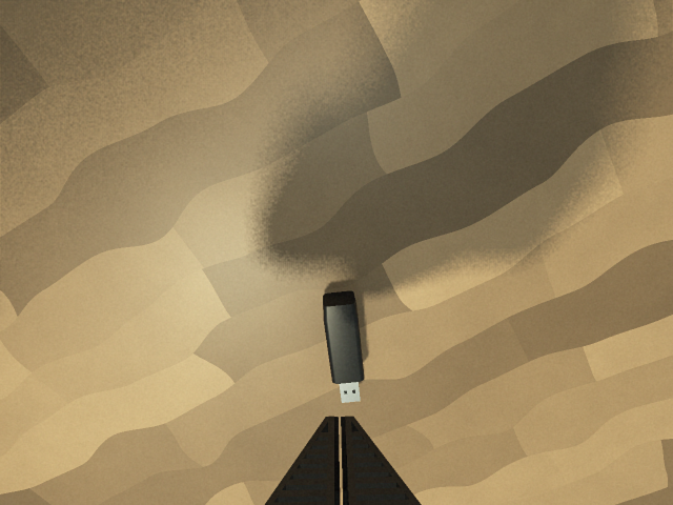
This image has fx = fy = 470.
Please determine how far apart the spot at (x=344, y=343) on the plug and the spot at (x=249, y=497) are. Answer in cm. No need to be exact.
My estimate is 11 cm.

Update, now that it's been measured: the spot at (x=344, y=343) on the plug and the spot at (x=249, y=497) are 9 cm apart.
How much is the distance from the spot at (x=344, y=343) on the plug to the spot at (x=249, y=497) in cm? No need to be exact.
It comes to 9 cm.

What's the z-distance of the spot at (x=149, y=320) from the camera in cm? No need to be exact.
It's 15 cm away.

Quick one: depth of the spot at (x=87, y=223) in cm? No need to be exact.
That's 14 cm.

